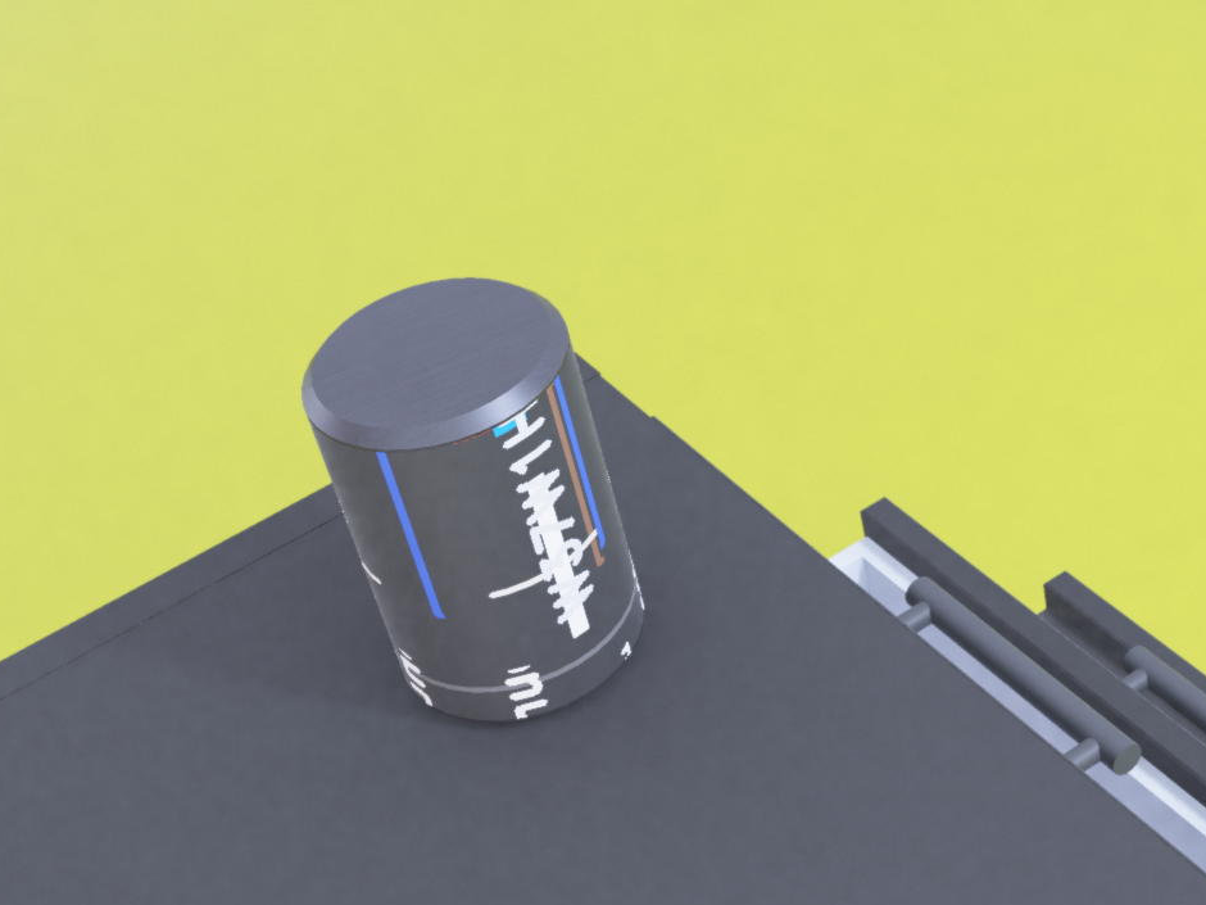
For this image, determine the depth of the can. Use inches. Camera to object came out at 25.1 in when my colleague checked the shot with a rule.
25.1
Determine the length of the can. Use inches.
5
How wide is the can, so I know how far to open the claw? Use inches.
2.8
